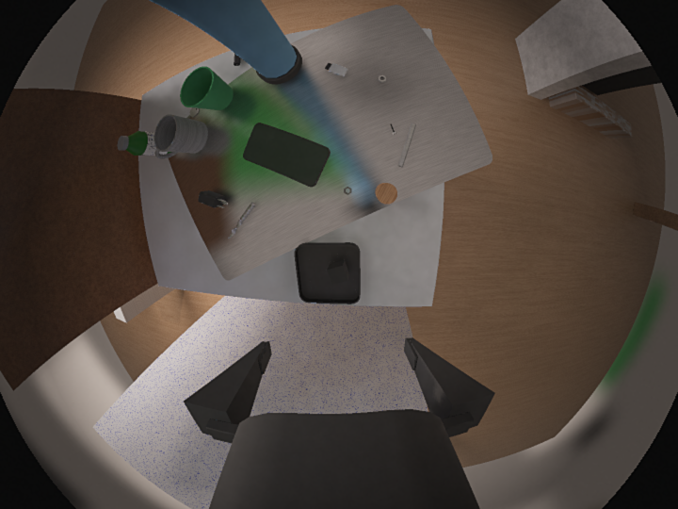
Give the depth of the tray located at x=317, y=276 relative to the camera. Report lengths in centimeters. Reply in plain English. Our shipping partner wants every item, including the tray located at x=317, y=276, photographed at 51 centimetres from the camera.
Its depth is about 44.4 cm.
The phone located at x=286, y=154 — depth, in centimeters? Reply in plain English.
37.2 cm.
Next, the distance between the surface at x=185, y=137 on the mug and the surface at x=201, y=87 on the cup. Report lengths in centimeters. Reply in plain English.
Roughly 11.4 cm in a straight line.
